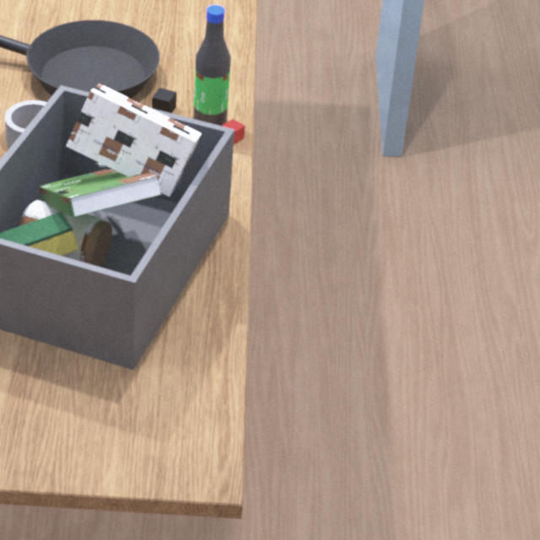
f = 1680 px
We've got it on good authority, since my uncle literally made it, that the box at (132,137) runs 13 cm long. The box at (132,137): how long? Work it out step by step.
True size: about 13.0 cm (as stated)
No estimate is needed, so the answer is 13.0 cm.
